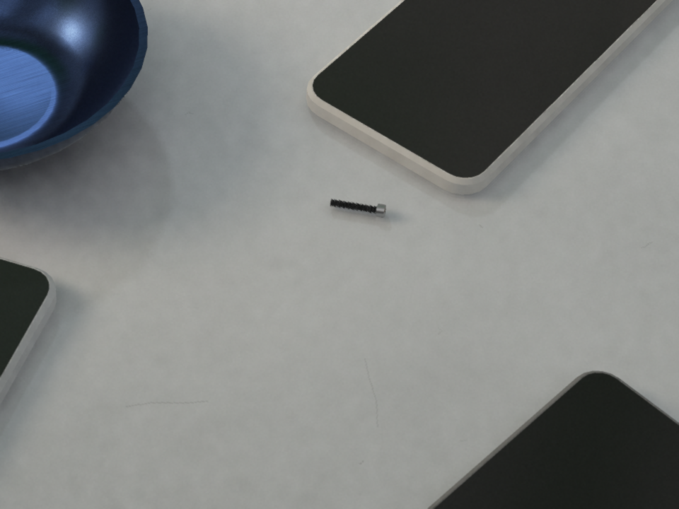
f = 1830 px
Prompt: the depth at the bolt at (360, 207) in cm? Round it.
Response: about 63 cm

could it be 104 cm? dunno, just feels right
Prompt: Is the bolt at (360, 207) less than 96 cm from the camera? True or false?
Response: true

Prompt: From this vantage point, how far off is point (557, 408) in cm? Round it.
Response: about 57 cm

